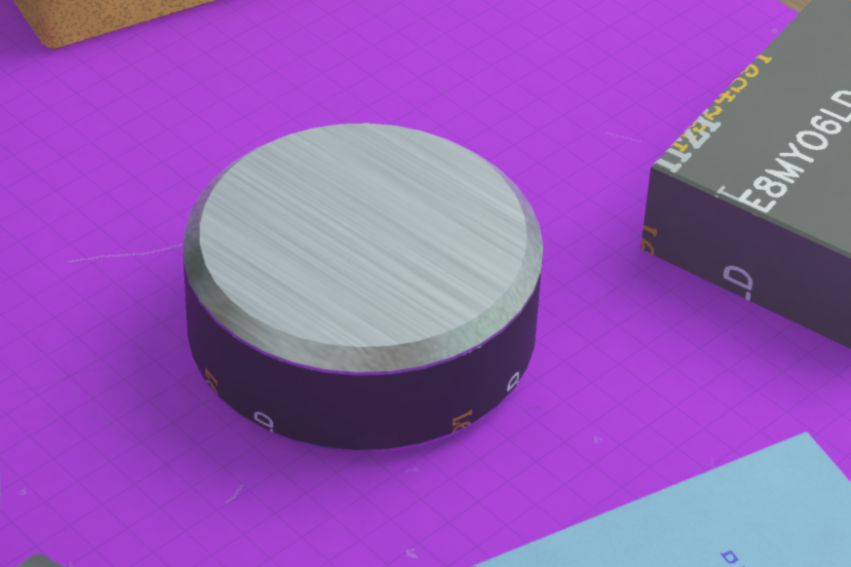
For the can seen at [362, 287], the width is 82 millimetres.
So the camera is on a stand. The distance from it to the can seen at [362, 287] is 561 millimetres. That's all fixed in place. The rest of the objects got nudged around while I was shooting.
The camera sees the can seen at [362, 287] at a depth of 561 millimetres.
